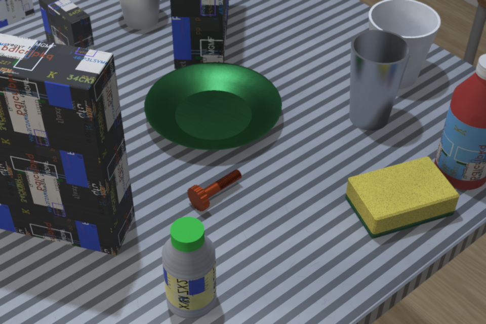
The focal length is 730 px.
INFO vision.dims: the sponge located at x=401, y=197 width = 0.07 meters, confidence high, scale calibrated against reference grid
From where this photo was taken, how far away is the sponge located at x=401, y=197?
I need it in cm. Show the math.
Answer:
Actual span ≈ 7.0 cm, as given
Opposite edges: (393, 165), (411, 227)
Span in the image = √((411 - 393)² + (227 - 165)²) = 65 px
Distance from the camera = focal length × actual span / span in the image = 730 × 7.0 / 65 = 78.6 cm
